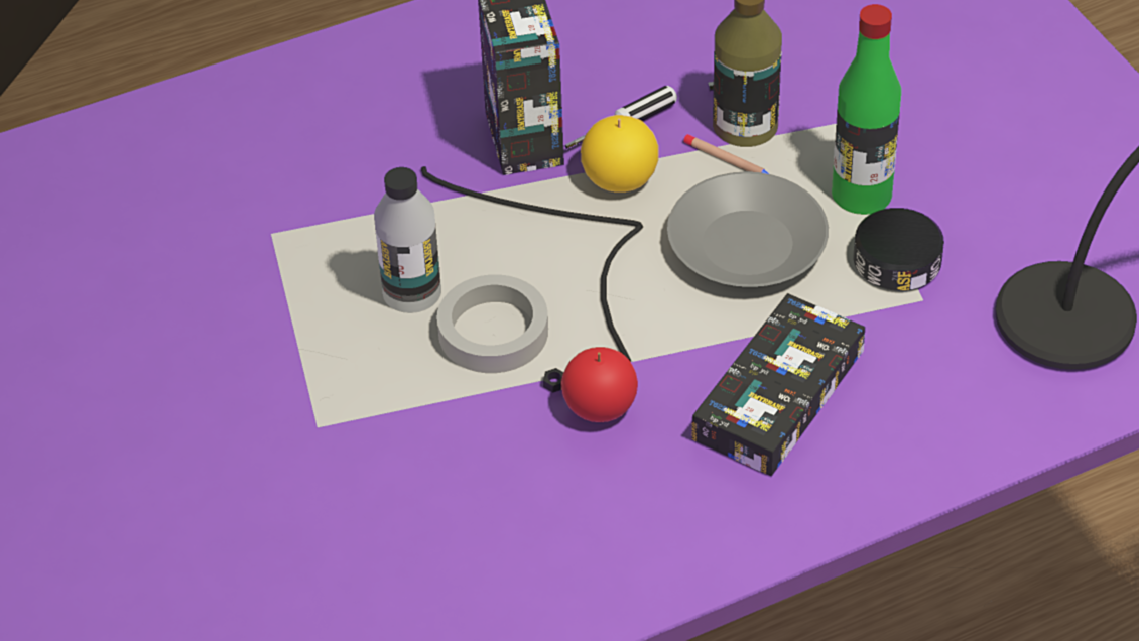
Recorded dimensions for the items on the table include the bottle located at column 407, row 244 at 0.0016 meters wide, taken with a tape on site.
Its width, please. About 0.05 meters, going by the photo. Is 0.0016 meters a typo?
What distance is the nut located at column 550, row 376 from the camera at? 2.32 meters
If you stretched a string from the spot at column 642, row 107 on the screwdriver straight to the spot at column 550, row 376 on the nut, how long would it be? 0.36 meters
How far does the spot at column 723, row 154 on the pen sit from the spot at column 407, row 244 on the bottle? 0.37 meters
